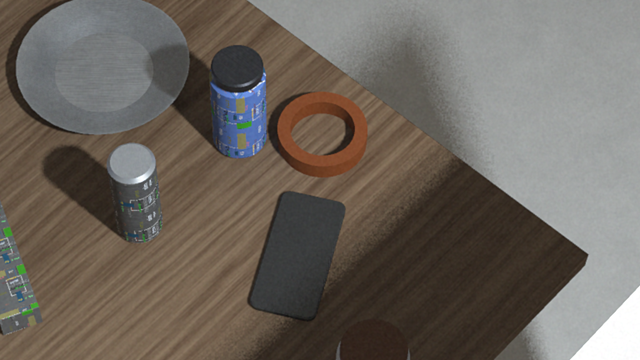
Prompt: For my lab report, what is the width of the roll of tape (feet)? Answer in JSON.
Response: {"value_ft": 0.3}

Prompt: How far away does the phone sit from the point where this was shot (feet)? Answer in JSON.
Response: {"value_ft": 6.1}

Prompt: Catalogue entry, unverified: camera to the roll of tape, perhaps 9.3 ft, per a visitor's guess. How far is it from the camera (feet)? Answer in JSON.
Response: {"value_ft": 6.4}

